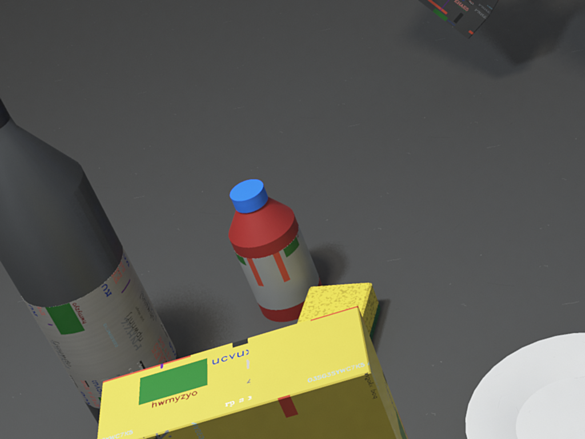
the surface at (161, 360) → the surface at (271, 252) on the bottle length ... 13 centimetres
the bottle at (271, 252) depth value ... 96.2 centimetres
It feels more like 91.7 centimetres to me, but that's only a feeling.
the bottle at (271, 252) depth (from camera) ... 96.2 centimetres
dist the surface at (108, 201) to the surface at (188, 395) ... 65.3 centimetres
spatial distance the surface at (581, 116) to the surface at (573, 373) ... 35.5 centimetres
